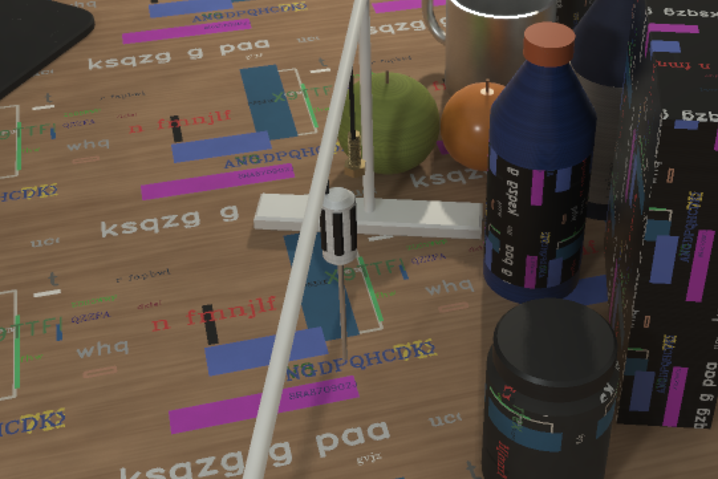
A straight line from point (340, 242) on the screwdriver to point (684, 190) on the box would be 18 centimetres long.
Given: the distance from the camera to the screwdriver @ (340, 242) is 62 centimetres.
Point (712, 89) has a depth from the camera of 58 centimetres.
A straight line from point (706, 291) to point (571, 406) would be 10 centimetres long.
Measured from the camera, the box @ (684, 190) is 59 centimetres away.
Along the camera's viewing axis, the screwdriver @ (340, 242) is 62 centimetres out.
